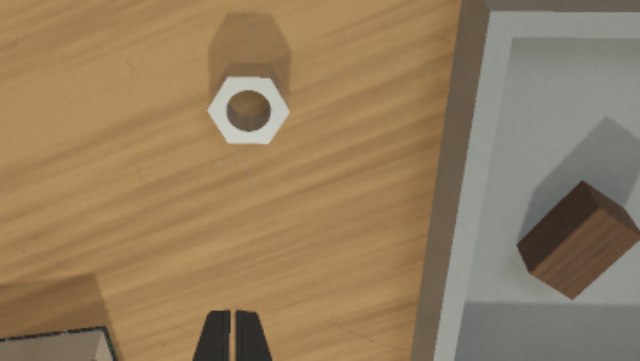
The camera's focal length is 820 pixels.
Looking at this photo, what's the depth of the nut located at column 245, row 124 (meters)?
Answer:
0.302 m
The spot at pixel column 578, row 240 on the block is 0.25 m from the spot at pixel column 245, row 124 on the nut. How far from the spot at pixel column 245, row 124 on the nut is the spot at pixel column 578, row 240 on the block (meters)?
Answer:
0.25 m
